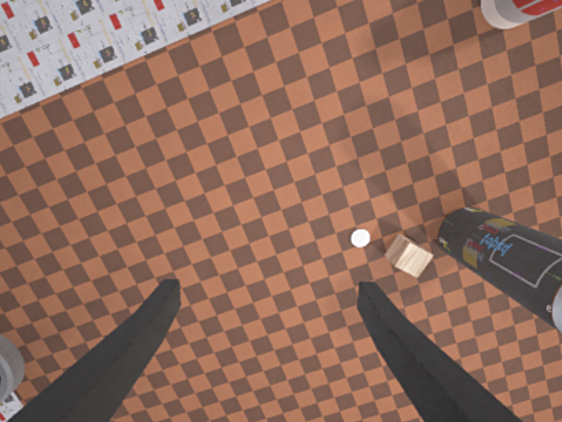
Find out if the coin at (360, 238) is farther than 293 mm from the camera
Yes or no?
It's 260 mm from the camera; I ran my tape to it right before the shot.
No.

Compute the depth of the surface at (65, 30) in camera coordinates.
~828 mm.

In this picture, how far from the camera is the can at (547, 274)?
~165 mm.

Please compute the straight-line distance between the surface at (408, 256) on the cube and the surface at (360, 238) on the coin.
~38 mm.

